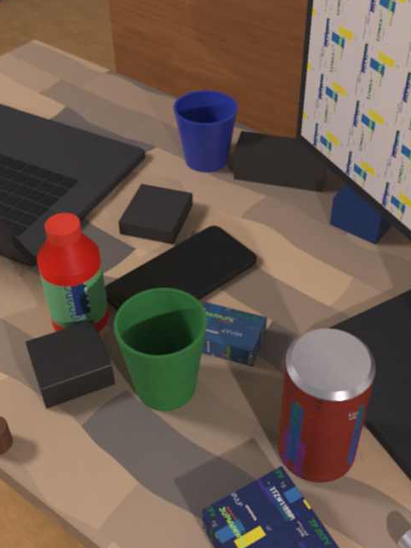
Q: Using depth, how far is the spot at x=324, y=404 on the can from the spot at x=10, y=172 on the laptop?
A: Roughly 528 millimeters.
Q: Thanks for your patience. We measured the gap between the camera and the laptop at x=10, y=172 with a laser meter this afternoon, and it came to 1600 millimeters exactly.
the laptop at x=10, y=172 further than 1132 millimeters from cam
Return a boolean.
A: True
